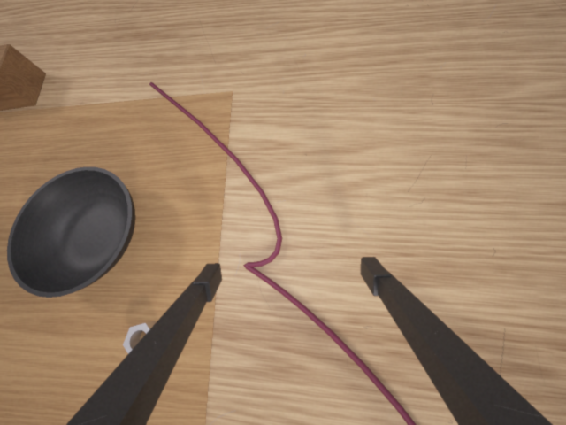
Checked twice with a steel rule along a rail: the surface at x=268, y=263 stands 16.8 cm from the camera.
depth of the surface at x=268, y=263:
16.8 cm
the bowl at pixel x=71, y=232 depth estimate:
19.2 cm
